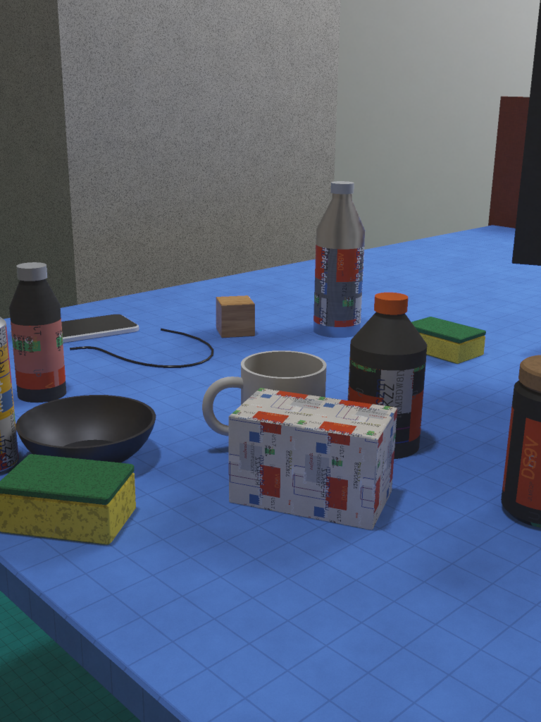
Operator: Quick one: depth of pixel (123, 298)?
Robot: That's 50.8 inches.
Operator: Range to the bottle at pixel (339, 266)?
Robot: Somewhere near 42.3 inches.
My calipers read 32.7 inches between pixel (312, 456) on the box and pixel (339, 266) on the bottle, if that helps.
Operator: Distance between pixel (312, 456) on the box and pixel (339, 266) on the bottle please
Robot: 32.7 inches
